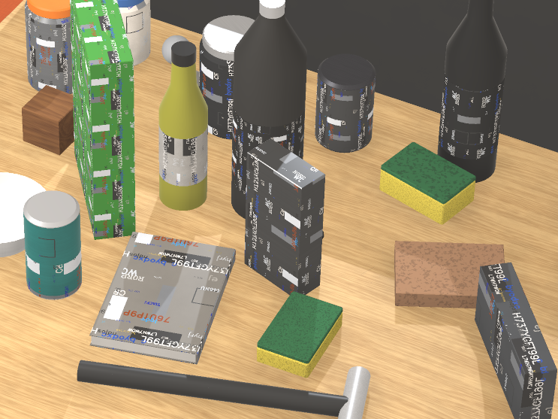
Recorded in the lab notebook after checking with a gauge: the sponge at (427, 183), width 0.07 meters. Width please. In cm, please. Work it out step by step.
Actual size ≈ 7.0 cm (given)
There's nothing to calculate: the width is 7.0 cm.
